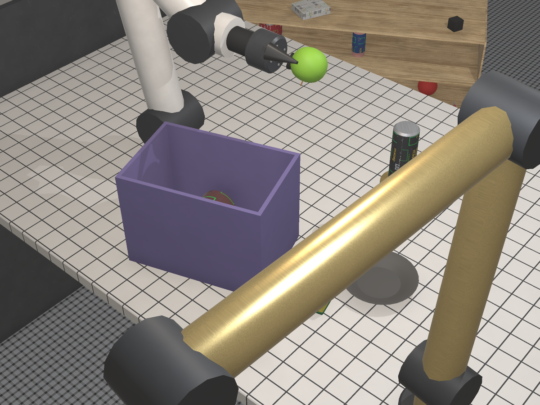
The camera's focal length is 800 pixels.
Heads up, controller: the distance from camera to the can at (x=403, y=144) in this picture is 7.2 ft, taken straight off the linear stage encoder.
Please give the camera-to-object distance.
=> The can at (x=403, y=144) sits 7.2 ft from the camera.
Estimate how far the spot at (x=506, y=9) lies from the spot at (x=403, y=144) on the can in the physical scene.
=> A string stretched from the spot at (x=403, y=144) on the can to the spot at (x=506, y=9) would measure 13.3 ft.
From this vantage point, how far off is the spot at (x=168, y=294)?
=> The depth of the spot at (x=168, y=294) is 7.1 ft.
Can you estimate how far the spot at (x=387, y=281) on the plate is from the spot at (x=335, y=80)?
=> The segment joining the spot at (x=387, y=281) on the plate and the spot at (x=335, y=80) has a length of 3.5 ft.
